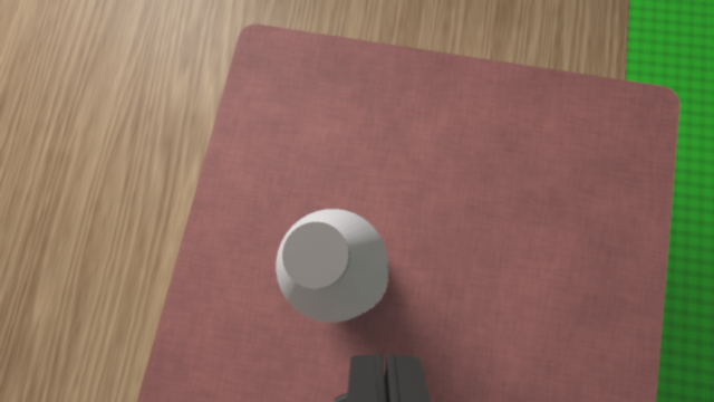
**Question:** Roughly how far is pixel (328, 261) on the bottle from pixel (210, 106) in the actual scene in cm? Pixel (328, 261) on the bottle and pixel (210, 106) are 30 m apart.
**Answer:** About 29.7cm, going by the photo. Is 30 m a typo?

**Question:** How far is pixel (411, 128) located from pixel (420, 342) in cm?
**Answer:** Around 18.8cm

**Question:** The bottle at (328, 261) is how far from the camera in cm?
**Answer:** Around 21cm

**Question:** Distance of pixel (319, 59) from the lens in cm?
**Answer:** Around 45.3cm

